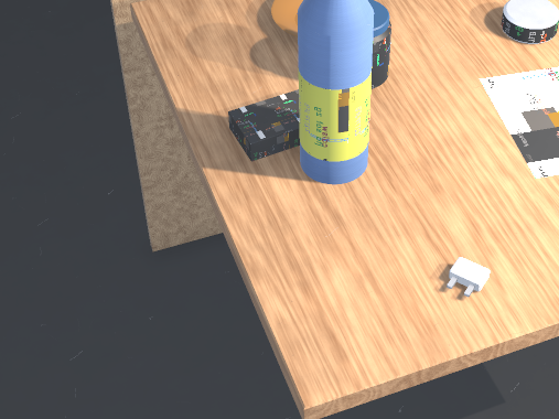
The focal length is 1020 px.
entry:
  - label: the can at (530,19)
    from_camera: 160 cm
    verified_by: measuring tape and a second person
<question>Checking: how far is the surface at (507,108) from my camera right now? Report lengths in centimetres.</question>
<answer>That's 150.6 cm.</answer>
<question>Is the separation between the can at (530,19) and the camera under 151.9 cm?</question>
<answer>no</answer>
